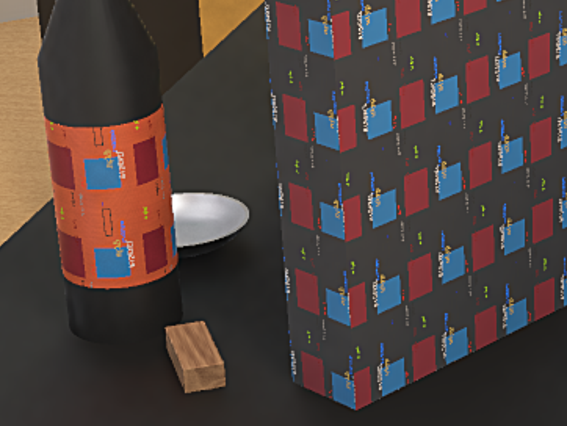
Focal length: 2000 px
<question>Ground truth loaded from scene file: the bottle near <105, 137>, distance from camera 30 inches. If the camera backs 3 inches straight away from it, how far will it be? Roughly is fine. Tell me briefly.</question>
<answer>That comes to 33 inches.</answer>
